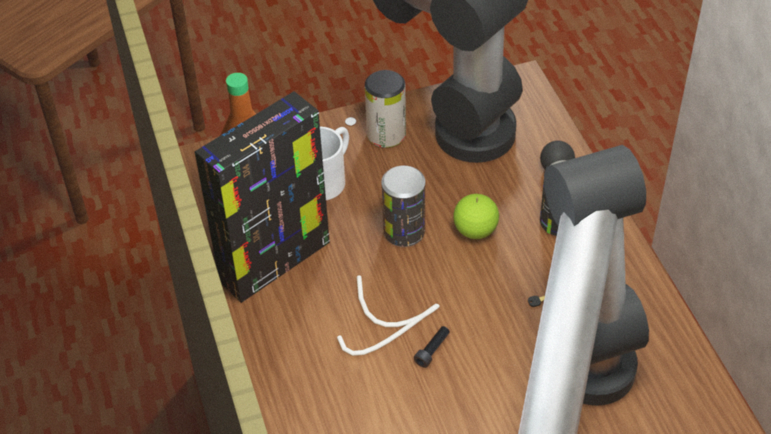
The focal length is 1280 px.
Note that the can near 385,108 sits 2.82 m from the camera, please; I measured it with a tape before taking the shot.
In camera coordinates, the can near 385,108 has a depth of 2.82 m.
